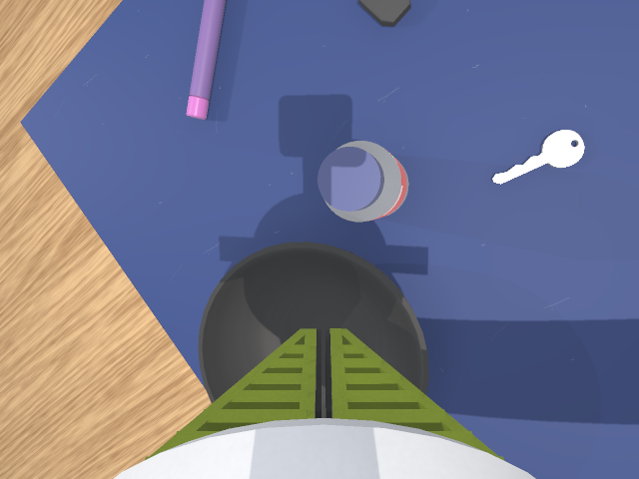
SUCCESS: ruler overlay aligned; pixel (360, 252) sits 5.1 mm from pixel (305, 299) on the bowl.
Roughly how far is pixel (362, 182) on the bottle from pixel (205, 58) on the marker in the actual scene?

17 cm

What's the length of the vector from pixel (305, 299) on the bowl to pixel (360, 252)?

About 5.1 cm, going by the photo. Is 5.1 mm a typo?

